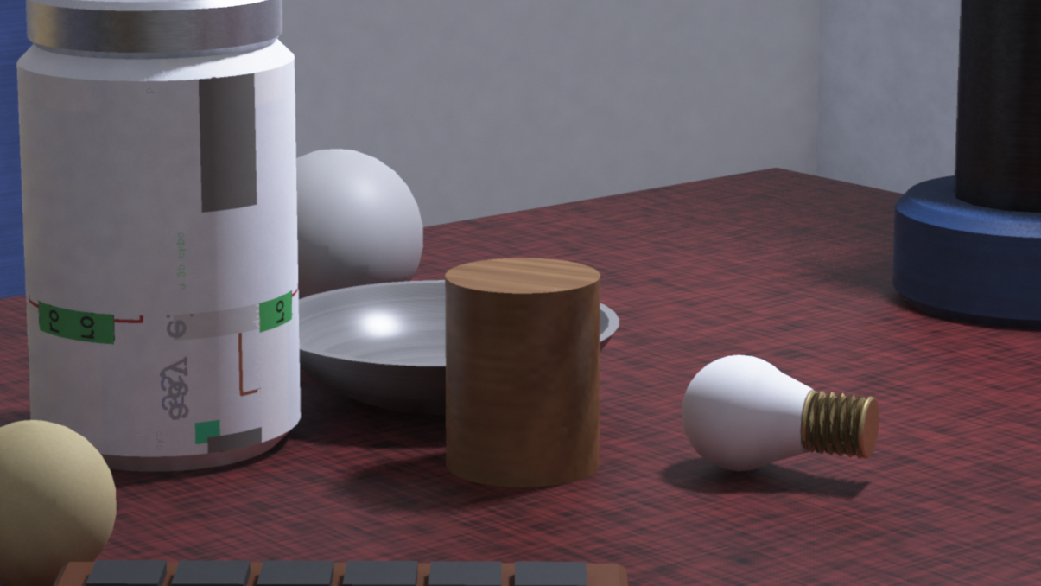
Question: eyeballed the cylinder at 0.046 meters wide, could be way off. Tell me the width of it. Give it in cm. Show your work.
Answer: Depth ≈ 75.8 cm
Edge pixels: (446, 372), (599, 372)
Apparent span = 599 - 446 = 153 px
Focal length ≈ 2850 px
Actual span = depth × apparent span / focal length = 75.8 × 153 / 2850 = 4.1 cm
